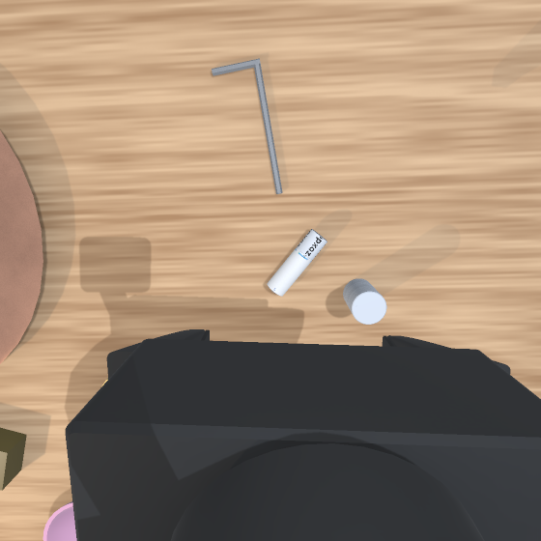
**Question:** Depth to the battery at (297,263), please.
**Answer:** 9.8 inches

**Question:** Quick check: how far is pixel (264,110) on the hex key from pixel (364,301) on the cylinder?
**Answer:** 5.5 inches

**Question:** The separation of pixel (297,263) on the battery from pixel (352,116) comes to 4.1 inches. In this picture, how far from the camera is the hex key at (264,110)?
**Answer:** 9.5 inches

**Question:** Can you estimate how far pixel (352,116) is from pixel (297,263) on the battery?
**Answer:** 4.1 inches

